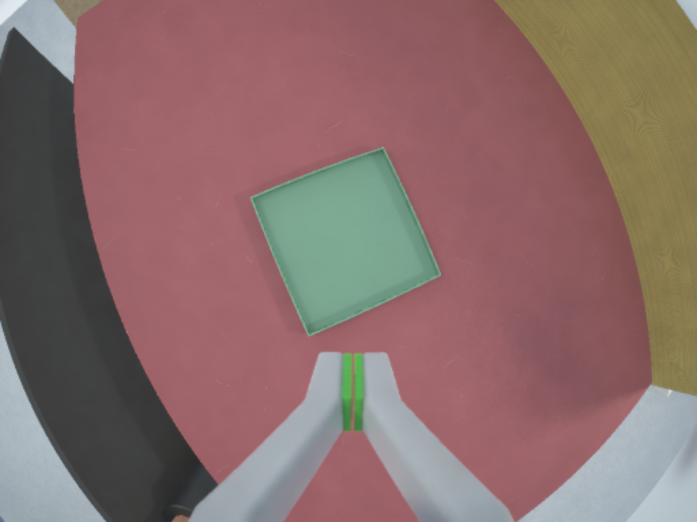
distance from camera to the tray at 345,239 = 0.404 meters
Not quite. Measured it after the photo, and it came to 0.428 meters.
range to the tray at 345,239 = 0.428 meters
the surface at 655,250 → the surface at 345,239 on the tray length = 0.727 meters
